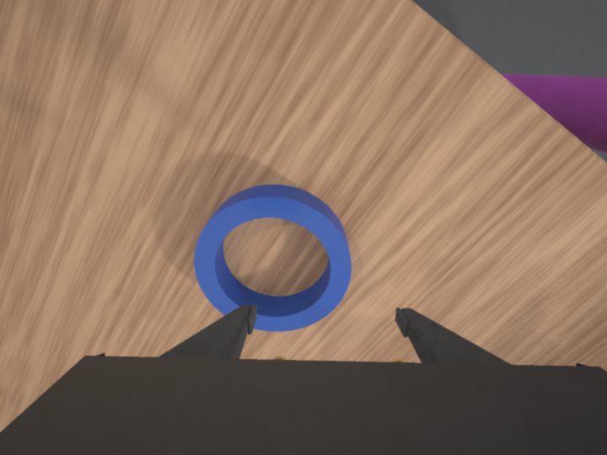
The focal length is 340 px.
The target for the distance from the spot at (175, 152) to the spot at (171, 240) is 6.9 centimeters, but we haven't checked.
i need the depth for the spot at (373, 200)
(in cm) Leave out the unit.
22.8
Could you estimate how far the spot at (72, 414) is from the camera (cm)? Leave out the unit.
7.4
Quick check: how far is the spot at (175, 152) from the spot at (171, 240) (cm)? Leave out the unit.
6.4
